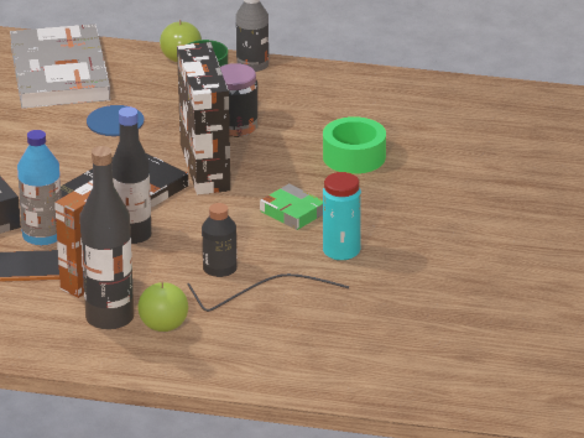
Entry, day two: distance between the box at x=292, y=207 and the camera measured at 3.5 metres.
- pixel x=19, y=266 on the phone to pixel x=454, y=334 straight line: 0.5 metres
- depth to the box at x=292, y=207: 3.5 metres
